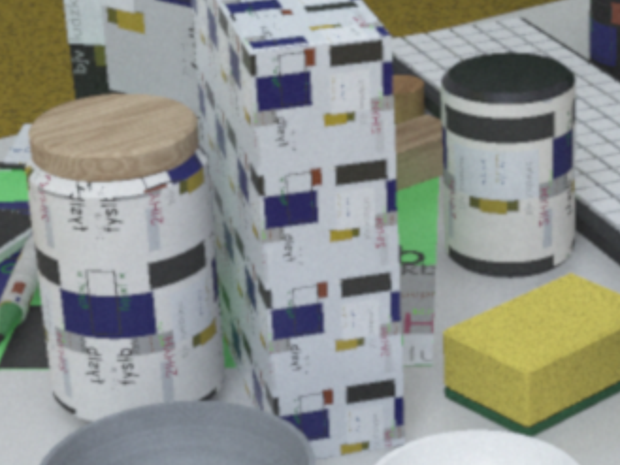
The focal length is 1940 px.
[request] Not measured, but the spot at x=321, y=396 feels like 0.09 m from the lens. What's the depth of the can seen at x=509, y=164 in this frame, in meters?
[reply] Approx. 1.05 m.
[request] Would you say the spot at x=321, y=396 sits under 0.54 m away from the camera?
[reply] No.
